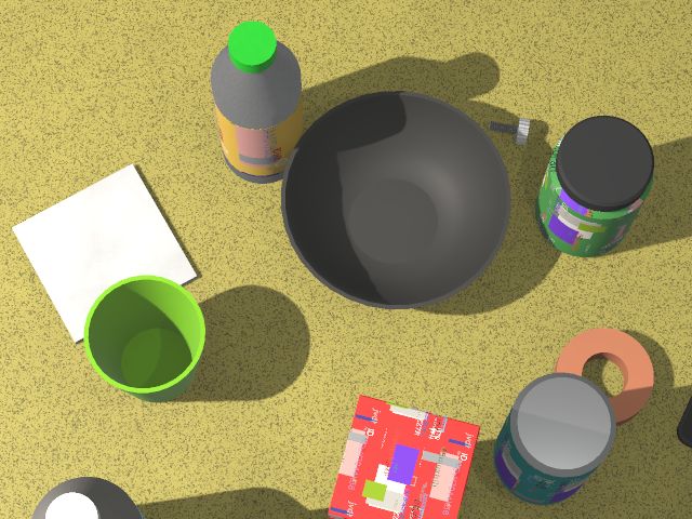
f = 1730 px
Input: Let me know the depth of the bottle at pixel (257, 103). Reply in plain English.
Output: 1114 millimetres or so.
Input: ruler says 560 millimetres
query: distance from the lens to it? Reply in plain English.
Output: No need to estimate: it's 560 millimetres.
